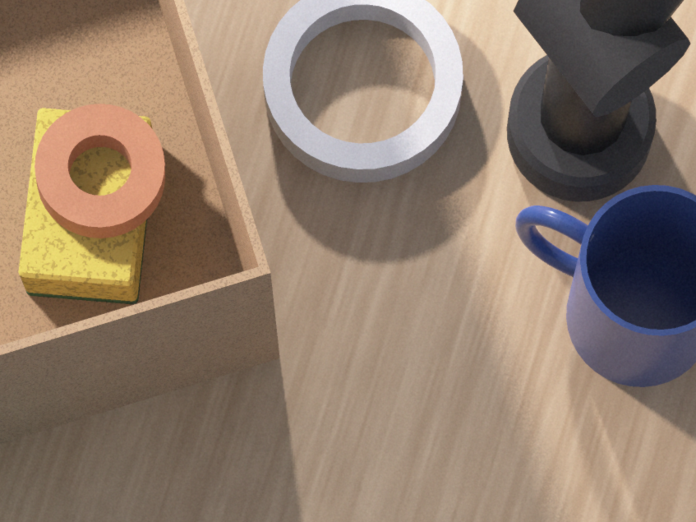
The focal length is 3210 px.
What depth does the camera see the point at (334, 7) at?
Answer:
I'd say 1.7 m.
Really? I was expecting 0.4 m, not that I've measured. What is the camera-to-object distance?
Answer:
I'd estimate 1.7 m.
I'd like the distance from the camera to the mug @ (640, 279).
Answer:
Estimated at 1.7 m.
